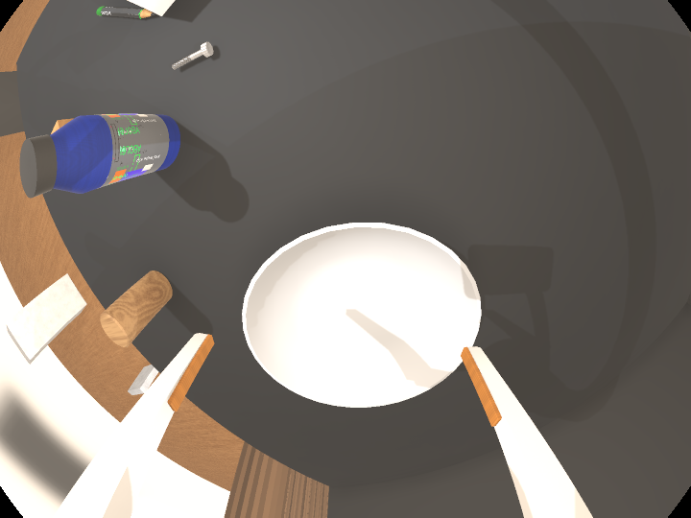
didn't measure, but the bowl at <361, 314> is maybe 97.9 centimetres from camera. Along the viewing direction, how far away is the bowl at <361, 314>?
21.3 centimetres
